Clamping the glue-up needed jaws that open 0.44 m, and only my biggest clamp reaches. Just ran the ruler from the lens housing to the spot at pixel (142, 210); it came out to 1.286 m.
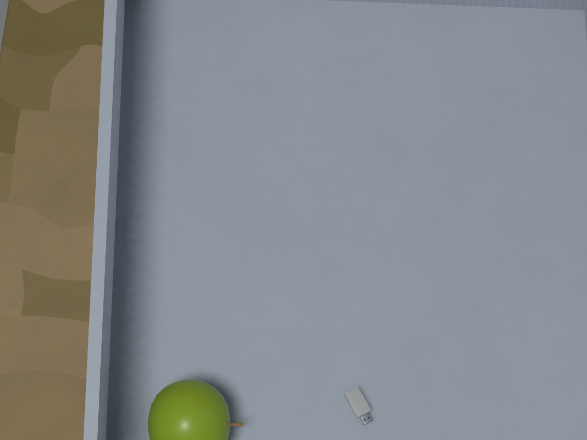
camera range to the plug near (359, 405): 1.236 m
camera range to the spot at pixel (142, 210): 1.286 m
